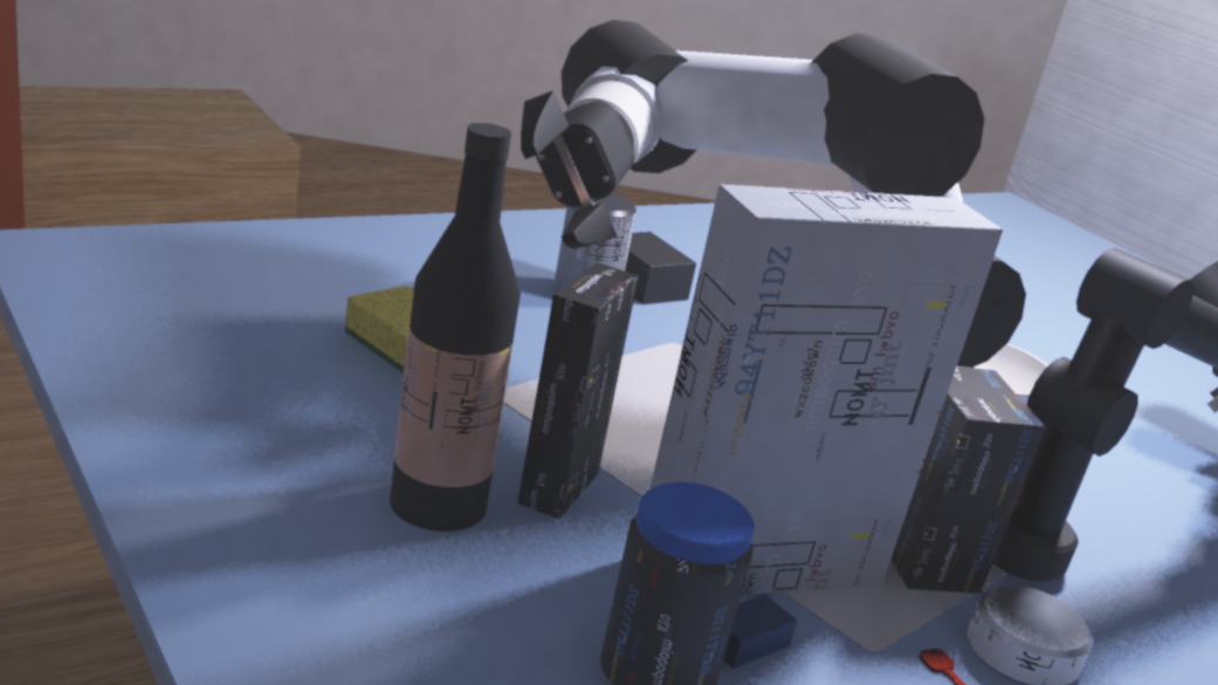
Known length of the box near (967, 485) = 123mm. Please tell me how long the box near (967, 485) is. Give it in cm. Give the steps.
Physical span = 12.3 cm, as given
So the length is 12.3 cm.
